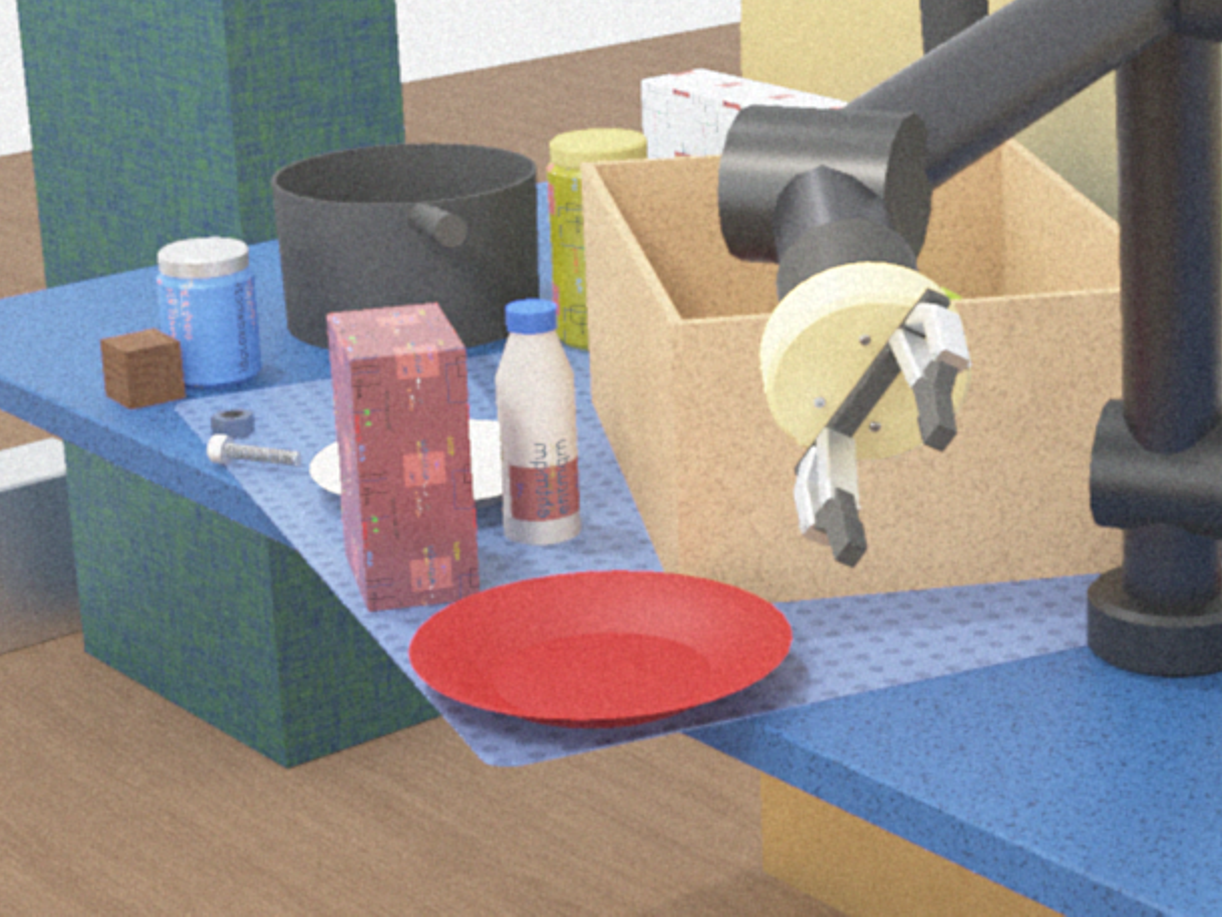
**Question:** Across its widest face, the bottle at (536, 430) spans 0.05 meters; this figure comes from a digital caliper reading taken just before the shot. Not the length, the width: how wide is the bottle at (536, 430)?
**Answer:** 0.05 meters.

